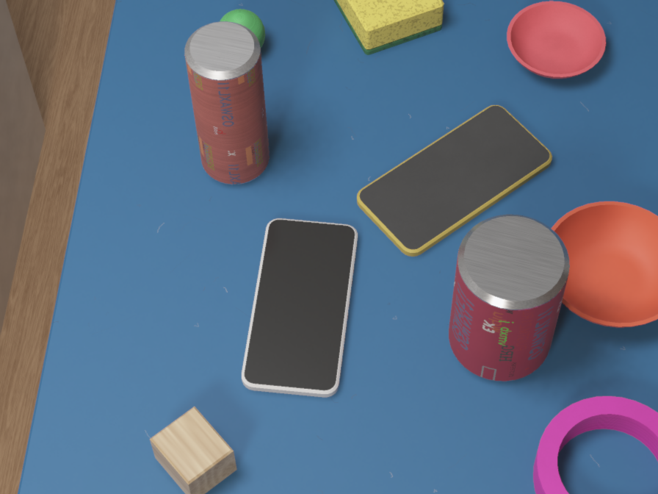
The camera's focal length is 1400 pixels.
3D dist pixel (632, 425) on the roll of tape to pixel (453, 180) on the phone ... 24 cm
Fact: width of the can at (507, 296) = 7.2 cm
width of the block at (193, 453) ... 4.2 cm
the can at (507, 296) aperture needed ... 7.2 cm
